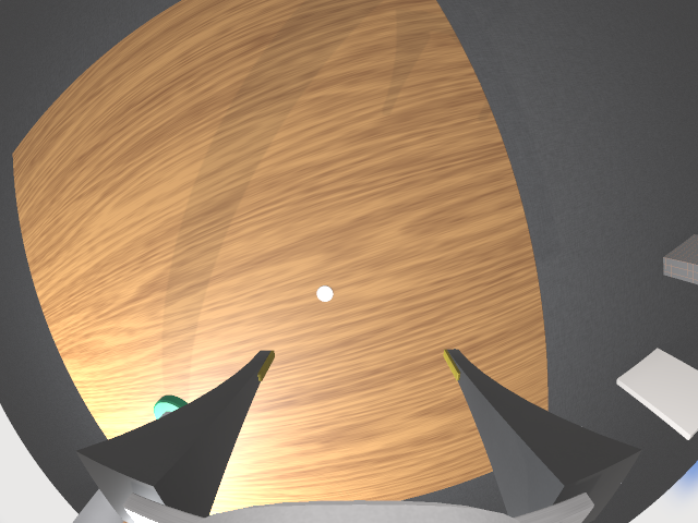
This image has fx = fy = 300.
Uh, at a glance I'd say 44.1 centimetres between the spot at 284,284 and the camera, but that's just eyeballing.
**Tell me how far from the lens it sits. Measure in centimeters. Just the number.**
37.3

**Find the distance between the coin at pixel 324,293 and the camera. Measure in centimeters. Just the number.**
37.1

